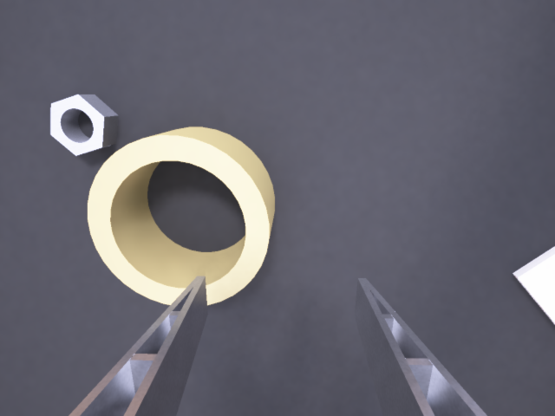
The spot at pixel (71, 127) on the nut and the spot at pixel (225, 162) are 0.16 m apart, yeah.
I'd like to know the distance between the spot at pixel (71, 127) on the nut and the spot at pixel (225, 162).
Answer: 0.16 m
